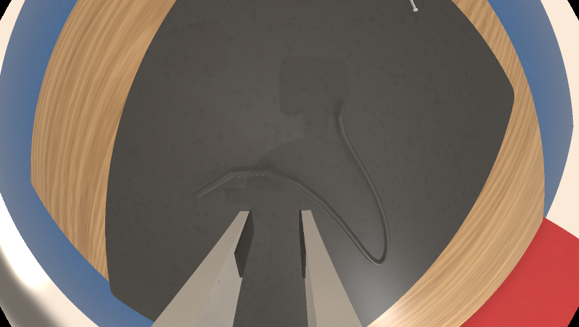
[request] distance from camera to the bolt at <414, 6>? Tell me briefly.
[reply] Somewhere near 4.7 inches.
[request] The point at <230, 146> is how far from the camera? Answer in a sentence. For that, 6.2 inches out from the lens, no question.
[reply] The camera is 6.2 inches from the point at <230, 146>.
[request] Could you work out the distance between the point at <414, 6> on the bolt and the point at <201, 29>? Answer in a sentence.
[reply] It comes to 7.9 inches.
